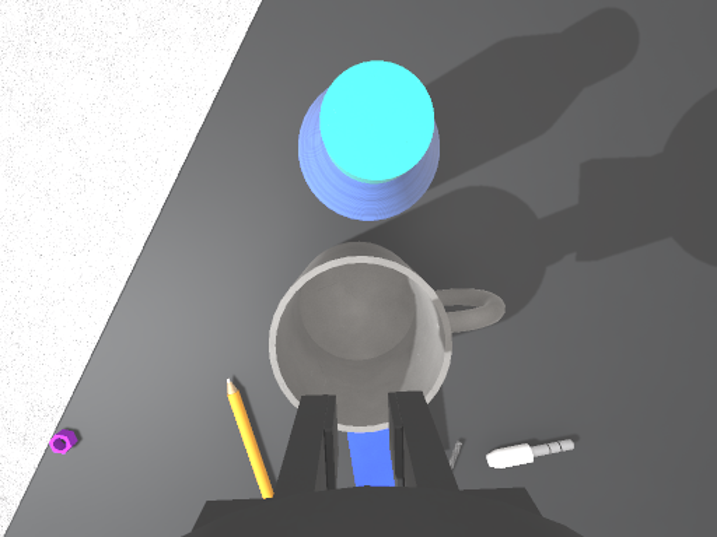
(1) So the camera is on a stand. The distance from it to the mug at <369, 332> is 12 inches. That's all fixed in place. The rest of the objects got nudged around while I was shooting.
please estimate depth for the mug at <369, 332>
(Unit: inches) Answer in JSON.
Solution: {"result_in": 12}
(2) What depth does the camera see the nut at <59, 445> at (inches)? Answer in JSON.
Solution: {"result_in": 12.3}
